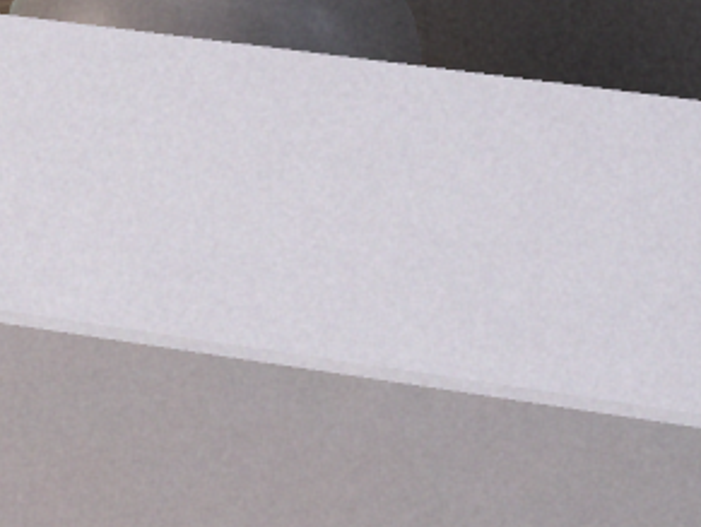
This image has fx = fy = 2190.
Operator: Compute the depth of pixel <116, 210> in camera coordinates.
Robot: ~20.3 centimeters
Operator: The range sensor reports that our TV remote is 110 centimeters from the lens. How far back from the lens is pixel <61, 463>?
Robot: ~19.7 centimeters
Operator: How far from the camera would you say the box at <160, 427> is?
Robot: ~19.2 centimeters
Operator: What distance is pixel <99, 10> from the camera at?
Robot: ~26.7 centimeters
